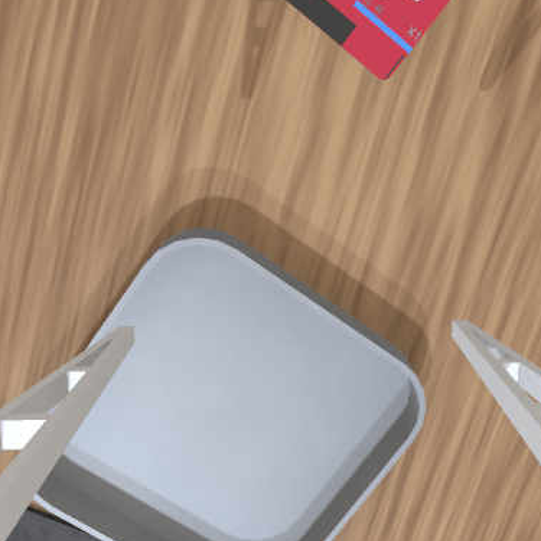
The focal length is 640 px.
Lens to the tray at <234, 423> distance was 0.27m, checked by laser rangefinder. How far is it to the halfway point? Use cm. 13.5
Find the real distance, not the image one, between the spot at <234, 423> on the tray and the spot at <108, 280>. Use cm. 7.9
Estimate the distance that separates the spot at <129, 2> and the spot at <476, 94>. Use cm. 13.4
